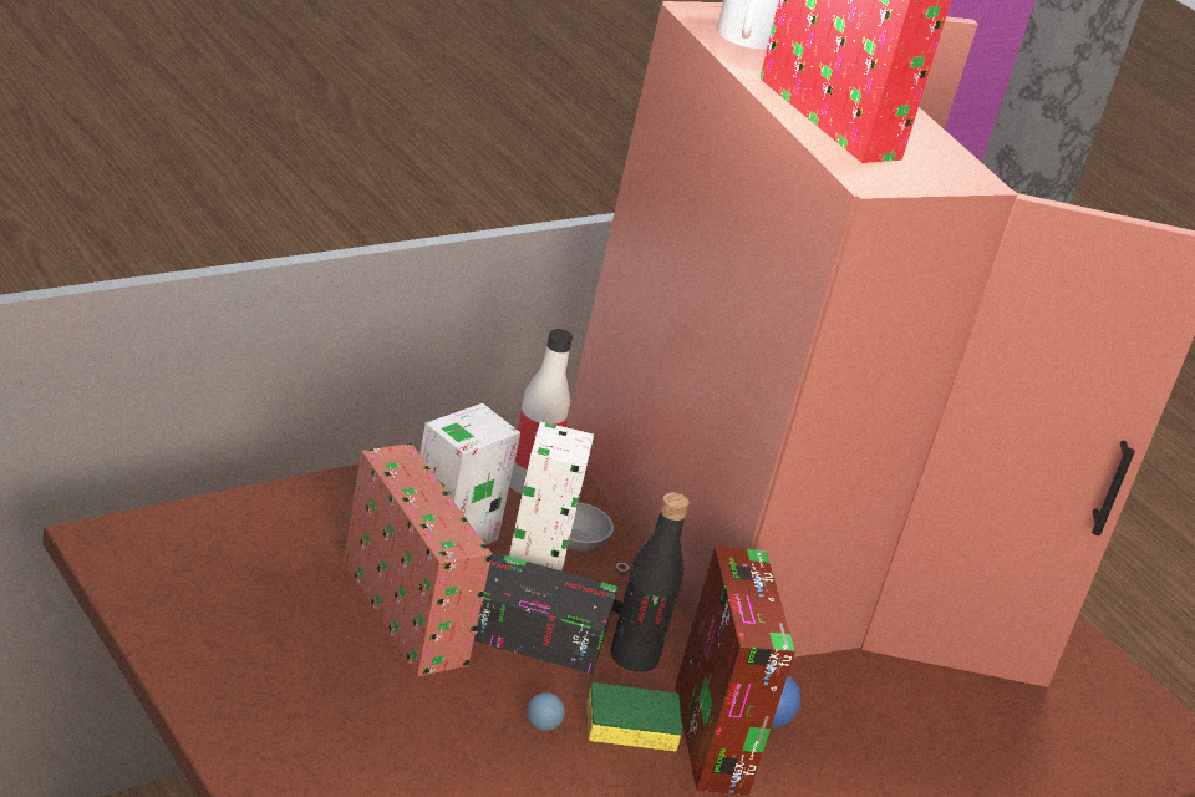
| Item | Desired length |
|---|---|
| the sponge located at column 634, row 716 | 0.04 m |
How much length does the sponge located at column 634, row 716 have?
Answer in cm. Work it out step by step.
Depth: about 224.7 cm
Opposite edges: (588, 711), (682, 723)
Apparent size = sqrt((682 - 588)^2 + (723 - 711)^2) = 95 px
Focal length: about 2000 px
True size = depth * apparent size / focal length = 224.7 * 95 / 2000 = 10.7 cm
